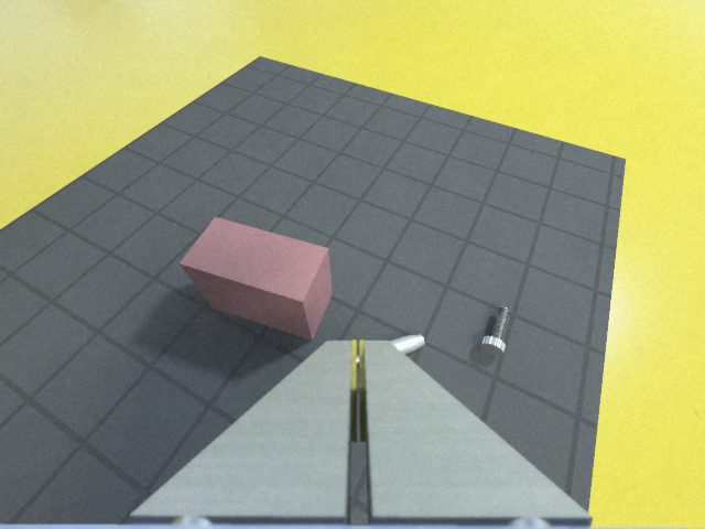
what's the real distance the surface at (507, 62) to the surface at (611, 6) Straight line: 25.3cm.
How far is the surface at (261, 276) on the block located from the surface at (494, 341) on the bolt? Around 12.1cm, point to point.
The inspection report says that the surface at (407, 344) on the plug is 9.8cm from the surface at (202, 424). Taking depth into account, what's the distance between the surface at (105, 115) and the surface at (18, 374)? 22.1cm
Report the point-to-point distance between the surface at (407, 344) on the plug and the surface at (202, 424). The answer is 9.8cm.
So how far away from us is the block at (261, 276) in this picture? 14cm from the camera.
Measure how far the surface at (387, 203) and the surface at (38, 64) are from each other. It comes to 38.4cm.
